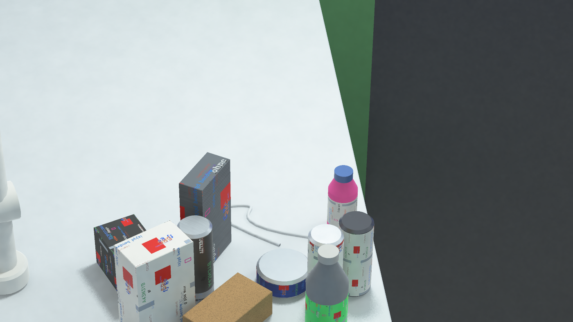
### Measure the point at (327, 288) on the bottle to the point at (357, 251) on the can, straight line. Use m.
0.15 meters

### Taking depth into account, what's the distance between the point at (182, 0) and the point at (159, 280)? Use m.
0.96 meters

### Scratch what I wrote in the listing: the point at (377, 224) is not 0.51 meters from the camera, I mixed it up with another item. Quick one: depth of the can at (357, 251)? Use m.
2.33 meters

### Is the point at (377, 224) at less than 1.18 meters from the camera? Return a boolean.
false

